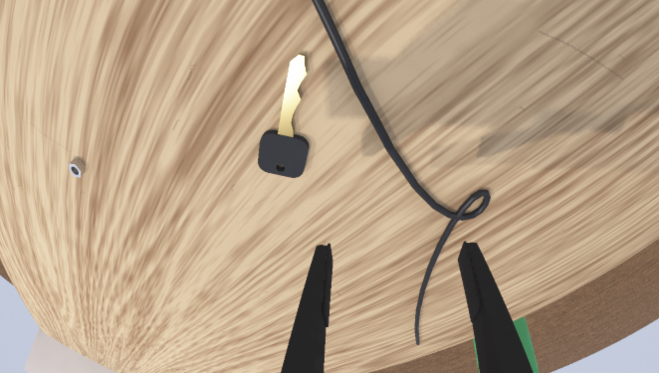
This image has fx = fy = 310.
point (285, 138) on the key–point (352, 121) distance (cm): 2.7
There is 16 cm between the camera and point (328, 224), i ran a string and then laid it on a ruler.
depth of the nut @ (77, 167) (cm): 14
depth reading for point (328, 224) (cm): 16
